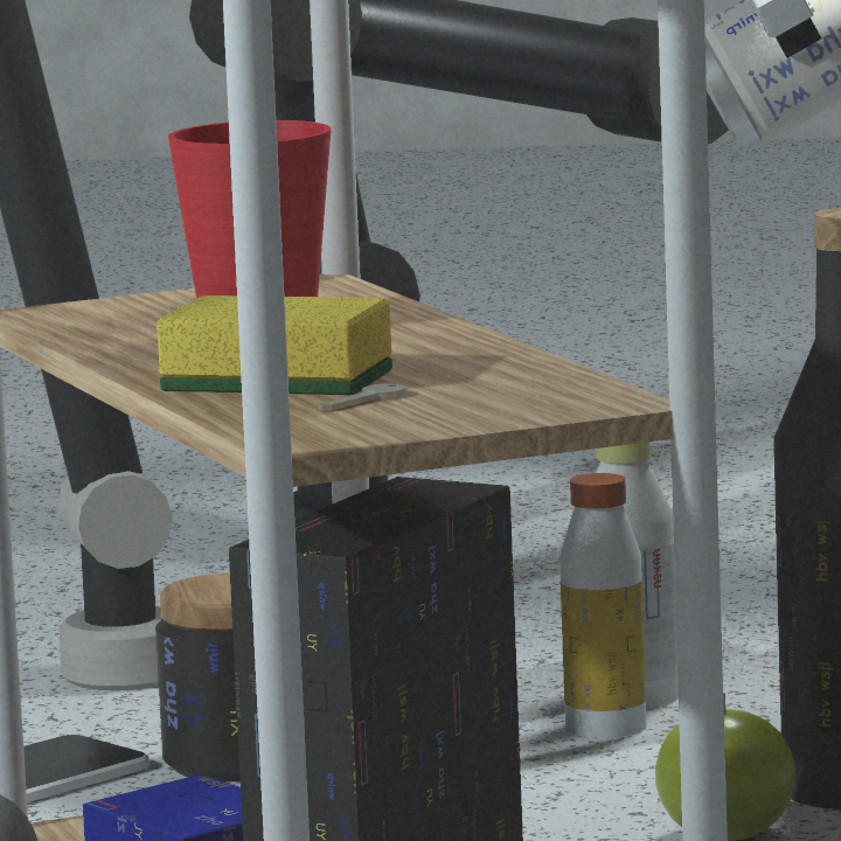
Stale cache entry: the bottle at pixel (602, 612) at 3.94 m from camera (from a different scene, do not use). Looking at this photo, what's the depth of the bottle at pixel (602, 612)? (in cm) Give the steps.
True span: about 14.4 cm
Edges: (597, 473), (606, 737)
Apparent span = sqrt((606 - 597)^2 + (737 - 473)^2) = 264 px
Focal length: about 4620 px
Depth = focal length * true span / apparent span = 4620 * 14.4 / 264 = 252.0 cm
